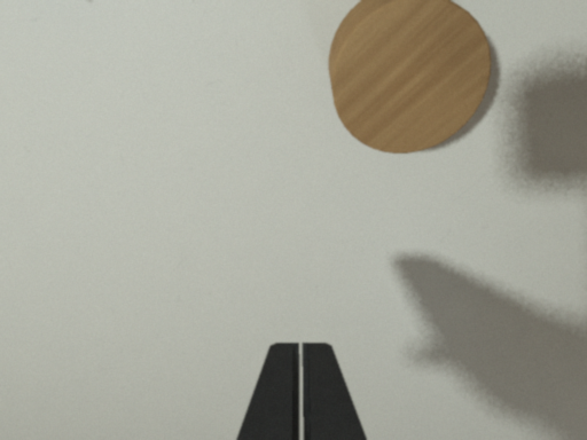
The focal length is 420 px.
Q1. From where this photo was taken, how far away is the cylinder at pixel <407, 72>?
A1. 0.16 m

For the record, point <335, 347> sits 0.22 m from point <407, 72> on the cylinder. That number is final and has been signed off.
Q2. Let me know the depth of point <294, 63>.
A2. 0.202 m

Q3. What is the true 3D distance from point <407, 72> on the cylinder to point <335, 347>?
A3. 0.22 m

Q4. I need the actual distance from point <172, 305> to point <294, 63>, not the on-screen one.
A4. 0.188 m

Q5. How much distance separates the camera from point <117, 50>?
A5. 0.201 m

